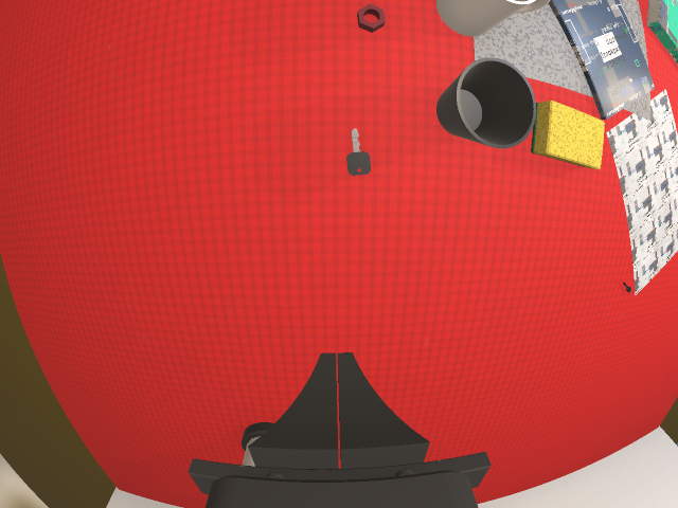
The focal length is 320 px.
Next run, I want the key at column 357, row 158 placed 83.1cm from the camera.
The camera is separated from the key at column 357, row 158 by 30.9cm.
